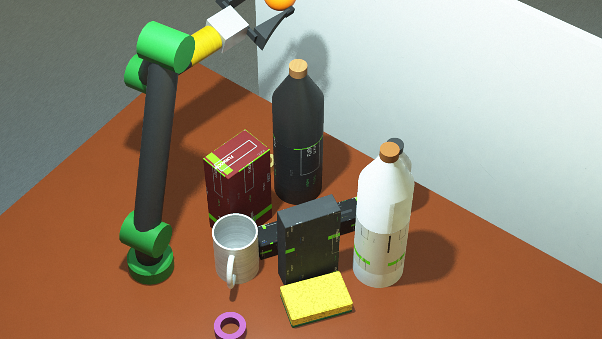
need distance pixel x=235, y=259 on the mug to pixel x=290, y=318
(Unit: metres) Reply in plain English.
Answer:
~0.13 meters
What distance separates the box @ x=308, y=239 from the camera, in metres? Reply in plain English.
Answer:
It's 1.78 meters away.
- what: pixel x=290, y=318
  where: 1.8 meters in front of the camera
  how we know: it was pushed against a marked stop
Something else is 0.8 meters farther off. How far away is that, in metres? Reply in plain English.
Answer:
It works out to 2.6 meters.
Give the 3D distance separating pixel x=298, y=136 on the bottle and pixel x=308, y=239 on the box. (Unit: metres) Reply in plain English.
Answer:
Straight line: 0.18 meters.
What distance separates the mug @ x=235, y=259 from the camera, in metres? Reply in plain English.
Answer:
It's 1.81 meters away.
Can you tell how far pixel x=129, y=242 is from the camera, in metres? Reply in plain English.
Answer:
1.8 meters.
